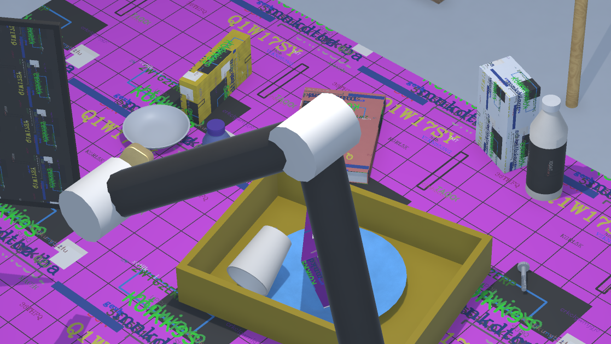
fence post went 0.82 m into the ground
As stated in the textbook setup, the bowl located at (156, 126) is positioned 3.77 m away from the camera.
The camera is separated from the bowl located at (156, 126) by 3.77 m.
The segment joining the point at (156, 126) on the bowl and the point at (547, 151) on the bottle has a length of 0.78 m.
